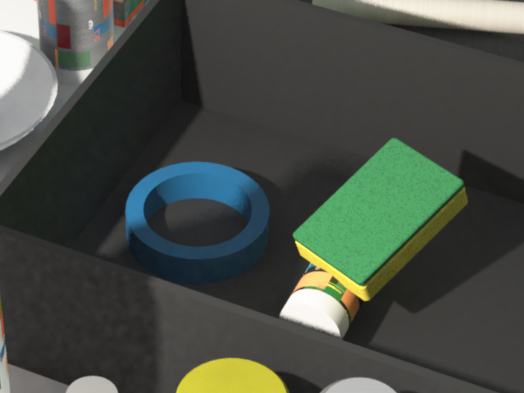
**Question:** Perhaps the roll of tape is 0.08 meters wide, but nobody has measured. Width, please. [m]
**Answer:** roughly 0.1 meters

